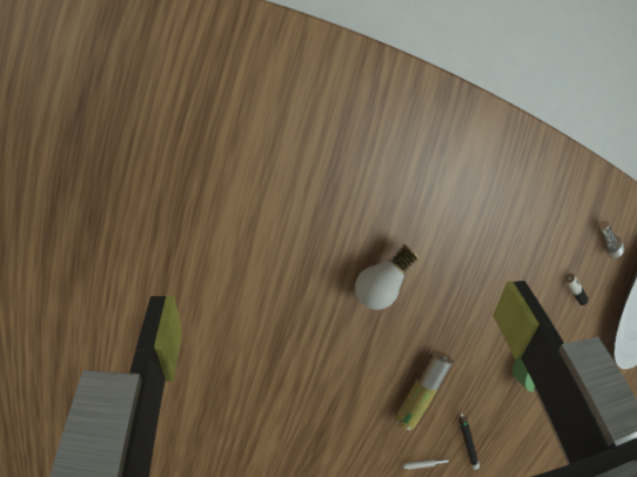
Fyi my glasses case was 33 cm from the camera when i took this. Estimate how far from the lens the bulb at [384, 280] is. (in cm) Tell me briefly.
It's about 24 cm away.
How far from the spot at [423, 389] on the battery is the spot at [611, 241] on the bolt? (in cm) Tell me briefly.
Roughly 21.5 cm.
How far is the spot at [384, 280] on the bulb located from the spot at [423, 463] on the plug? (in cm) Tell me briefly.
22.4 cm
